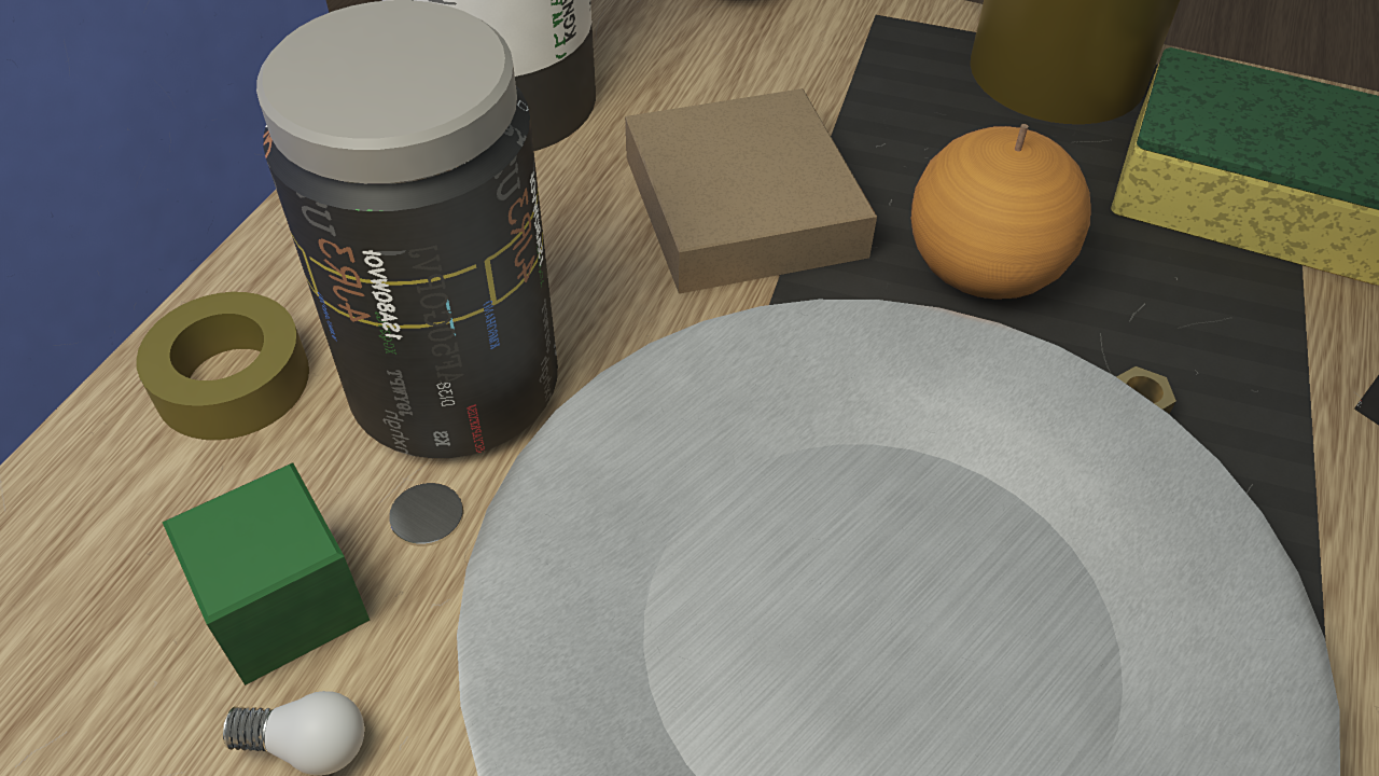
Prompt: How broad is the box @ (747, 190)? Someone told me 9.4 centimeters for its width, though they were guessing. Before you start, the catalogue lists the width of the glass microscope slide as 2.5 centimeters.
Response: around 8.4 centimeters

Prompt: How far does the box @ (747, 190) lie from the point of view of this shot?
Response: around 45.2 centimeters

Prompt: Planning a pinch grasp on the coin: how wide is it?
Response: around 2.4 centimeters

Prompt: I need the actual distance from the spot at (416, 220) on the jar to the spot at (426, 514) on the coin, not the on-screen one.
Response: around 11.2 centimeters

